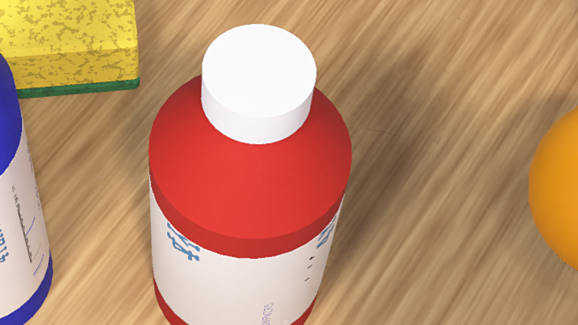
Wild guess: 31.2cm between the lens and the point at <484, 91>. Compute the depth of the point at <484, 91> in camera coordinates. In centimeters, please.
45.6 centimetres

